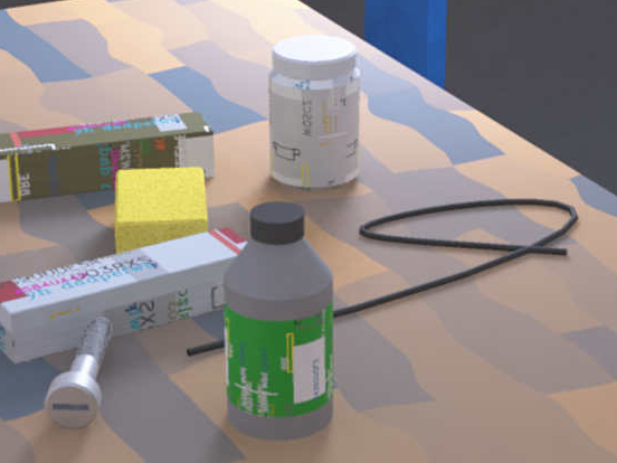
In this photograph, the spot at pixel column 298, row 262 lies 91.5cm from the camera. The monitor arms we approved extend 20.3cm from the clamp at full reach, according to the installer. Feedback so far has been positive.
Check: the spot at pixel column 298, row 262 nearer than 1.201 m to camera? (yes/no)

yes

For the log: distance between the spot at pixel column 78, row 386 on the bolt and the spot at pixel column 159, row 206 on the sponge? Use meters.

0.214

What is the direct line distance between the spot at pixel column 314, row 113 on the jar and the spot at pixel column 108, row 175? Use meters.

0.146

